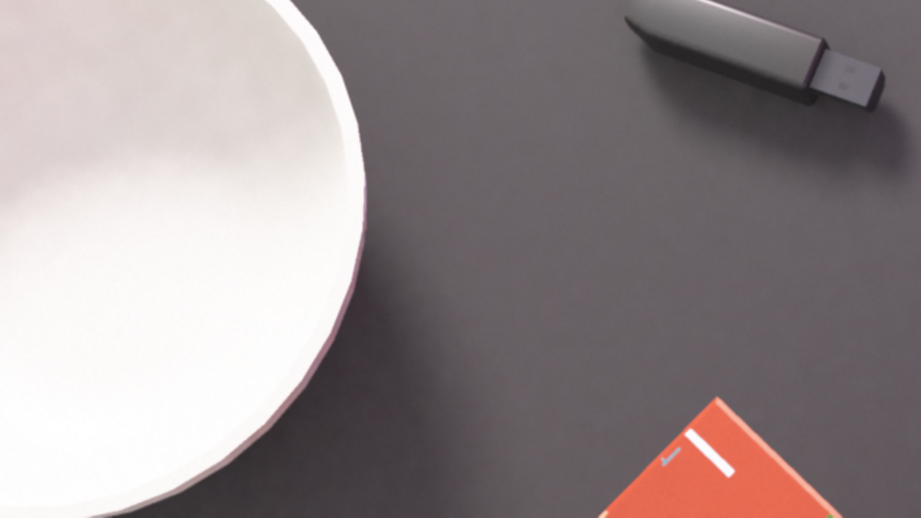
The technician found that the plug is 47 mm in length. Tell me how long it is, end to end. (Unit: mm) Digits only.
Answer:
47
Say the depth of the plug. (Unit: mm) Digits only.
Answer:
772
